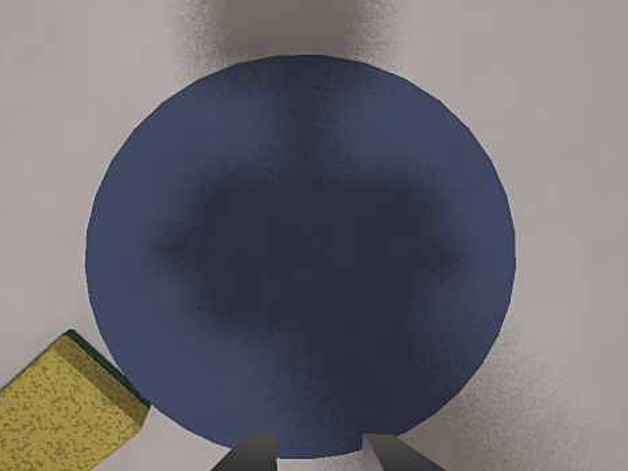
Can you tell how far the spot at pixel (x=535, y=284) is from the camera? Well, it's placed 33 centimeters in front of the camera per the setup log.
33 centimeters
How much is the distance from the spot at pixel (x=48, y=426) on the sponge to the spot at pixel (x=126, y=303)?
10.1 centimeters
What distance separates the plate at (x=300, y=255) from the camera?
30.9 centimeters
